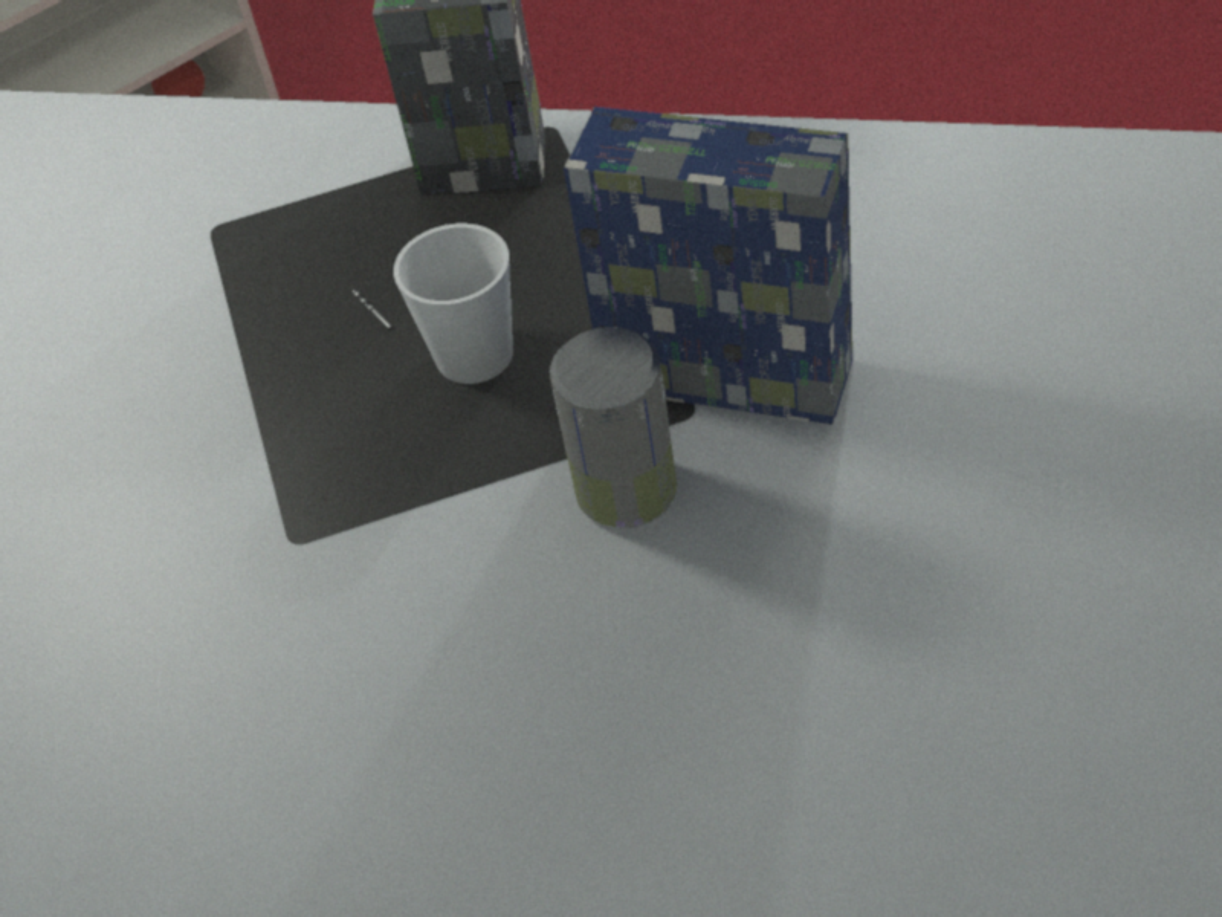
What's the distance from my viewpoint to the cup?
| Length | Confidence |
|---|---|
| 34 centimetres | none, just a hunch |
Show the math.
Actual size ≈ 10.6 cm
Edge pixels: (449, 225), (456, 381)
Apparent size = √((456 − 449)² + (381 − 225)²) = 156 px
Focal length ≈ 1750 px
Distance from the camera = focal length × actual size / apparent size = 1750 × 10.6 / 156 = 118.9 cm
